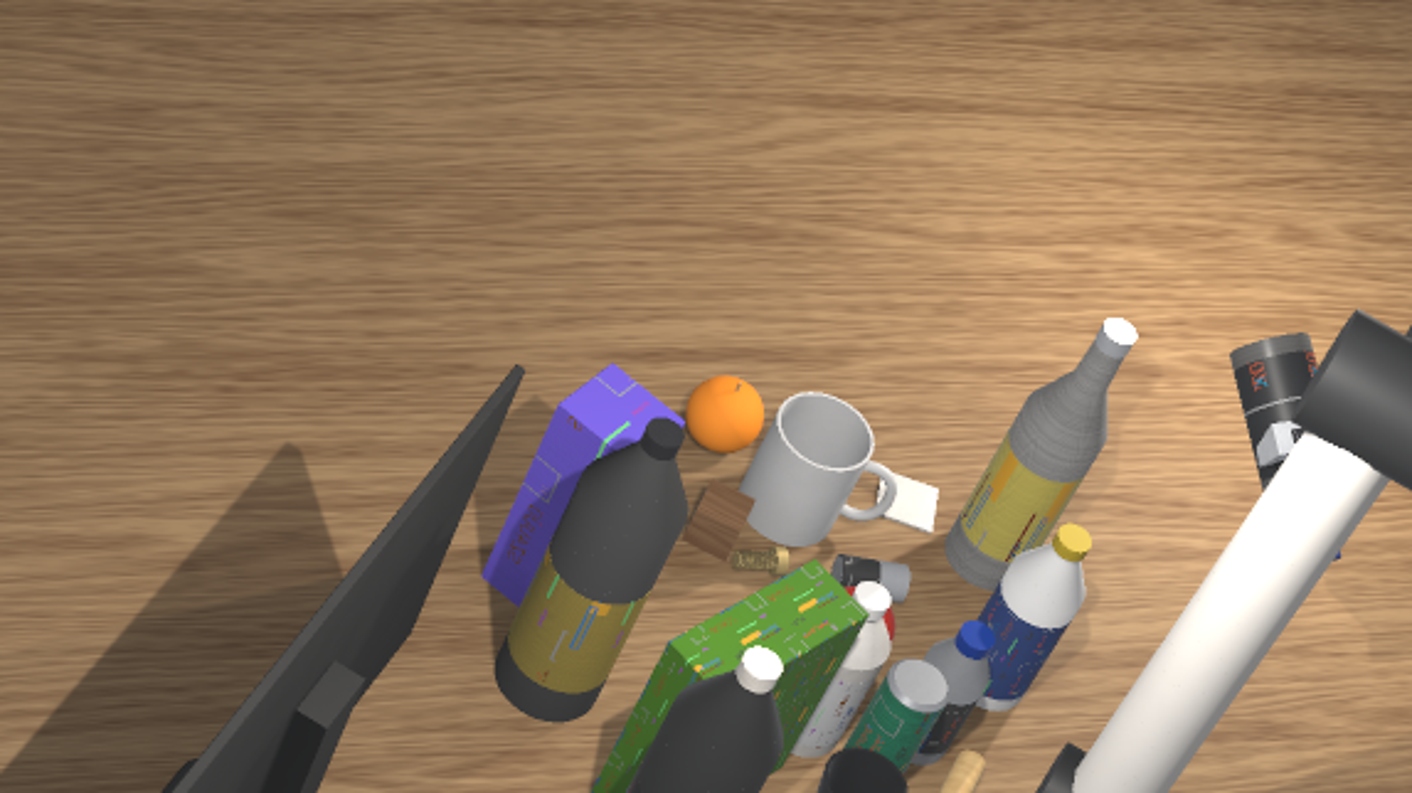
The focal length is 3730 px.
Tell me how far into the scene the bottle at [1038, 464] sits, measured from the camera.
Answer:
3.1m
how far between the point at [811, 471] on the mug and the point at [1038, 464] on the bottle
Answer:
0.2m
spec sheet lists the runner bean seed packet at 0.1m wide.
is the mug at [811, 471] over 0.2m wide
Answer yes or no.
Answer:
No
